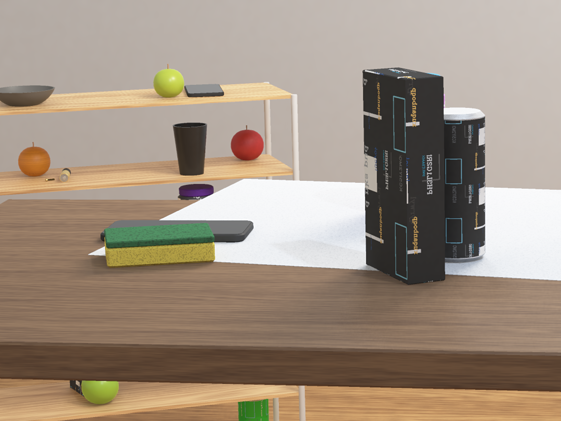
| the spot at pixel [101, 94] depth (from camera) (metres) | 3.33 |
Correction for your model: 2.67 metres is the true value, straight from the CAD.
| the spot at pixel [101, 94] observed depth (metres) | 2.67 |
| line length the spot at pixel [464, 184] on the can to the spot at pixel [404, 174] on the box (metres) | 0.08 |
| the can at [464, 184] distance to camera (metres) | 1.13 |
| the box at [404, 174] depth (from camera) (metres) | 1.07 |
